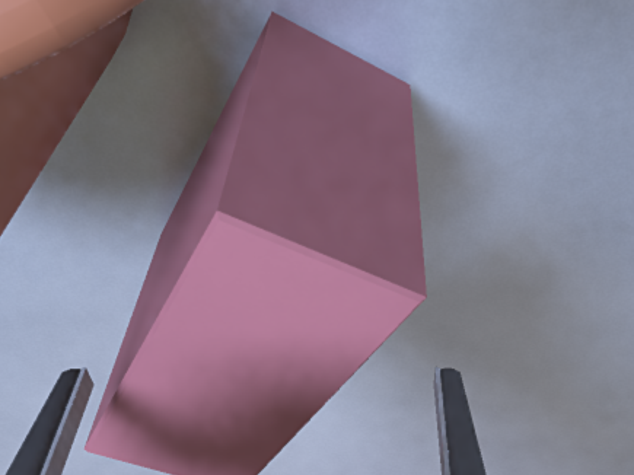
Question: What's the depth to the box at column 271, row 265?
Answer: 97 mm.

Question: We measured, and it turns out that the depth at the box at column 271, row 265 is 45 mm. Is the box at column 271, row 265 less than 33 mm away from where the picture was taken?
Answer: Nope.

